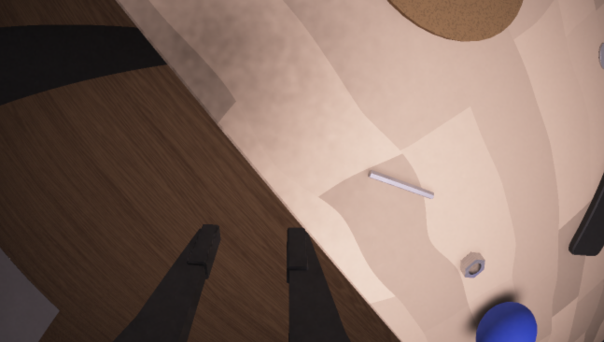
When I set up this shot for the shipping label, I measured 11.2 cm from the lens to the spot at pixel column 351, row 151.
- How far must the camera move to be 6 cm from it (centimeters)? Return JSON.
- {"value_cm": 5.2}
